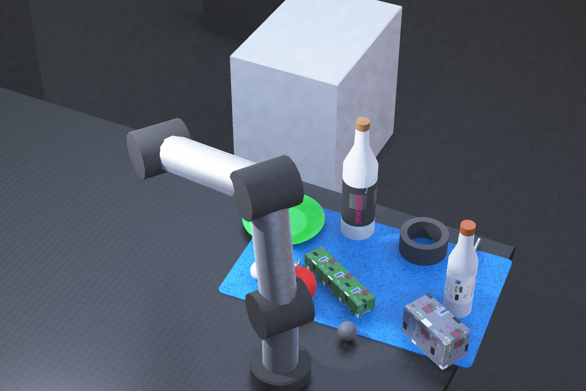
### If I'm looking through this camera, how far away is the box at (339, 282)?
7.6 feet, roughly.

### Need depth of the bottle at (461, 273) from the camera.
About 7.2 feet.

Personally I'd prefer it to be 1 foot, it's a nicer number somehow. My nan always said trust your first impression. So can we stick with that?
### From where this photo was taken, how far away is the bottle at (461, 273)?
7.2 feet.

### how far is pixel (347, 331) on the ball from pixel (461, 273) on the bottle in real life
Around 0.8 feet.

